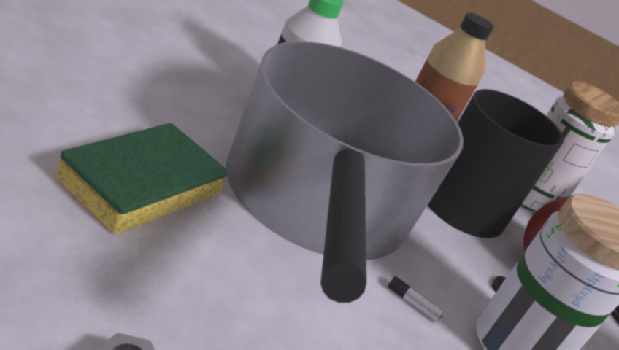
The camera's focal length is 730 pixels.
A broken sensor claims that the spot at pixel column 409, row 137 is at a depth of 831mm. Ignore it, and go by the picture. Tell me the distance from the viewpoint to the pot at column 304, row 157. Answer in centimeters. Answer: Approx. 51.3 centimetres.
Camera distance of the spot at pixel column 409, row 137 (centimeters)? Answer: Approx. 64.4 centimetres.
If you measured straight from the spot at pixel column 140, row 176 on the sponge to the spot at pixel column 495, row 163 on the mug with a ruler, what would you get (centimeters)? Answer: Approx. 29.4 centimetres.
